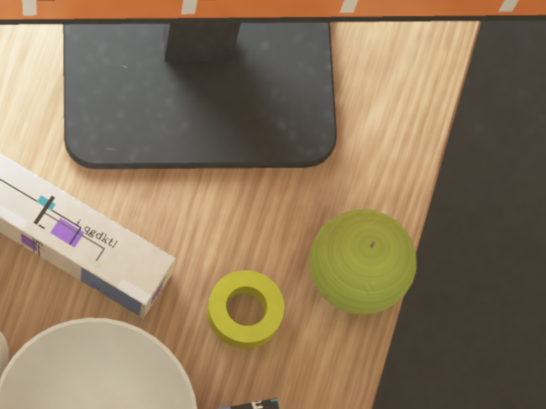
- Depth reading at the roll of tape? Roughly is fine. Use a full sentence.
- The depth of the roll of tape is 1.3 metres.
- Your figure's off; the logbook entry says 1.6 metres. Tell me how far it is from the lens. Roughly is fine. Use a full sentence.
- Seen from the camera, the roll of tape lies at a depth of 1.6 metres.
